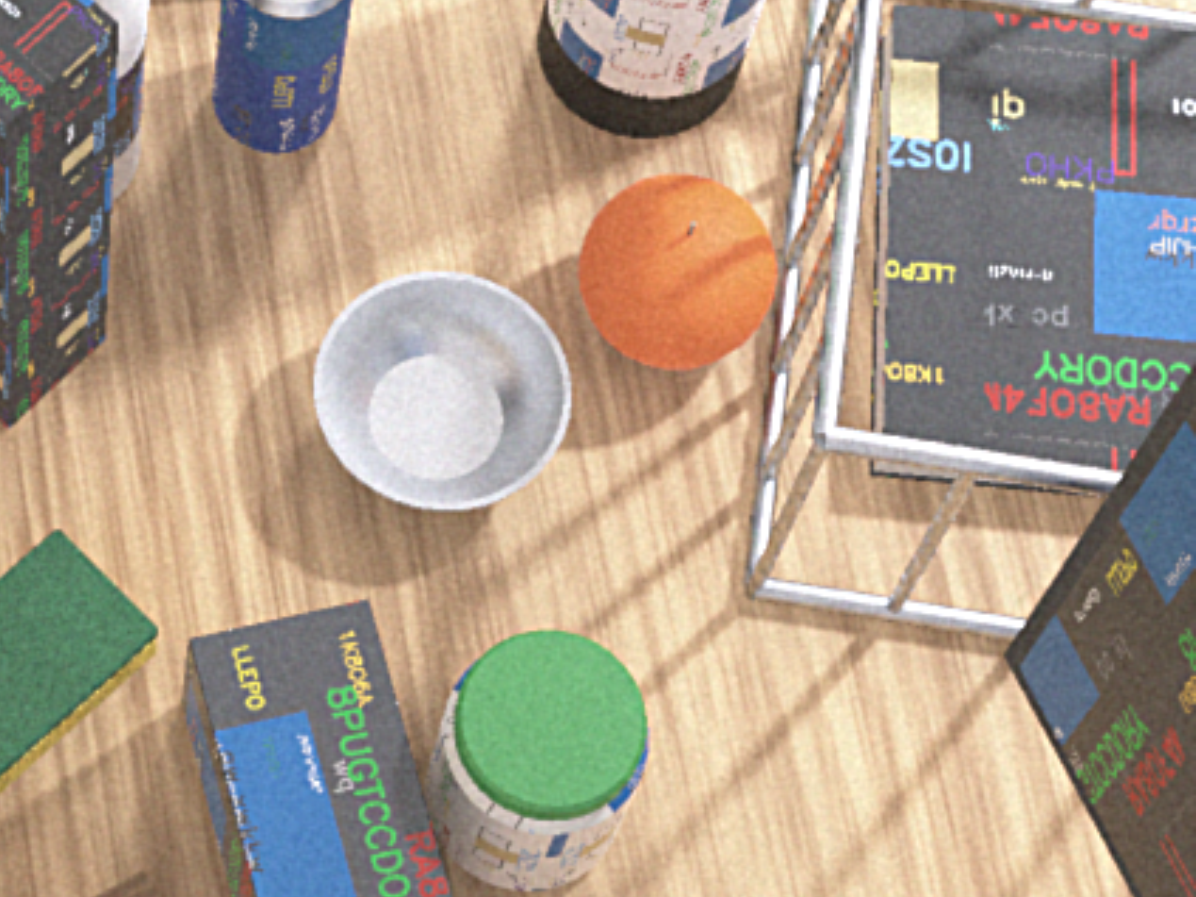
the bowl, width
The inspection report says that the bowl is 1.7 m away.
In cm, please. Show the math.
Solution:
Distance ≈ 170.0 cm (your figure)
Edges: (315, 391), (569, 391)
Apparent size = 569 - 315 = 254 px
Focal length ≈ 4240 px
Real size = distance × apparent size / focal length = 170.0 × 254 / 4240 = 10.2 cm
